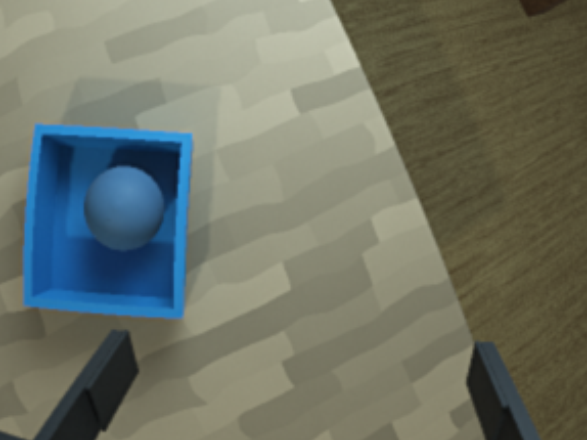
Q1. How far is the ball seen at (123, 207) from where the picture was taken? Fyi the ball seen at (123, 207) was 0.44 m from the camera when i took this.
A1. From what you told me, 0.44 m.

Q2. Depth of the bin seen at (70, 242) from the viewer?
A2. 0.513 m from the camera.

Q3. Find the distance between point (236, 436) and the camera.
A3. 0.553 m.

